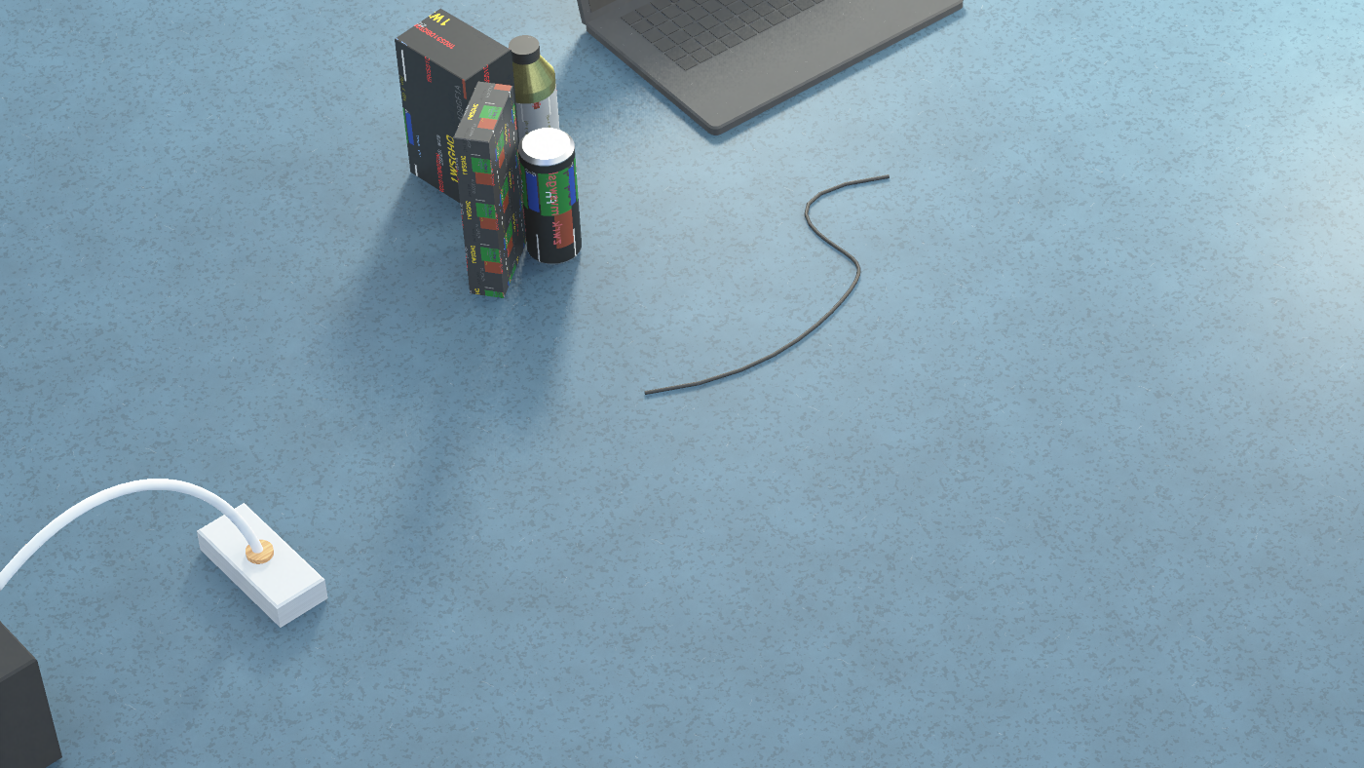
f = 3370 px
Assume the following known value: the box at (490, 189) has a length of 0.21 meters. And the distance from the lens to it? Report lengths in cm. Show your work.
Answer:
Real size = 21.0 cm (from the question)
Edge pixels: (480, 82), (499, 297)
Size in pixels = sqrt((499 - 480)^2 + (297 - 82)^2) = 216 px
Distance = focal length * real size / size in pixels = 3370 * 21.0 / 216 = 327.6 cm
